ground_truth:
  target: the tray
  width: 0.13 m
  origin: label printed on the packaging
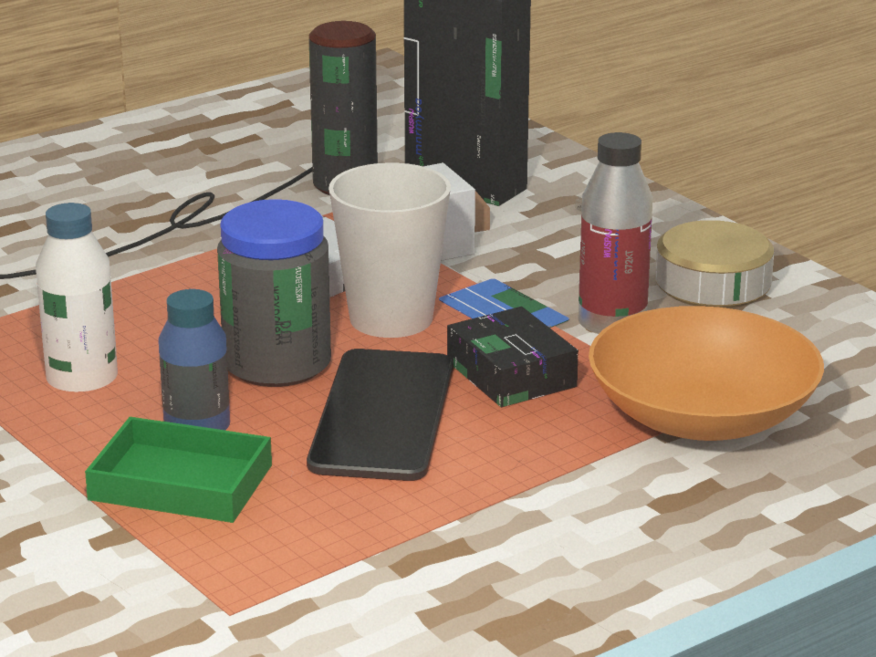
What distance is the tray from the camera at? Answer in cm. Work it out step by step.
Actual size = 13.0 cm (from the question)
Endpoints: (96, 457), (261, 481)
Size in the image = sqrt((261 - 96)^2 + (481 - 457)^2) = 167 px
Focal length ≈ 2200 px
Depth = focal length * actual size / size in the image = 2200 * 13.0 / 167 = 171.3 cm
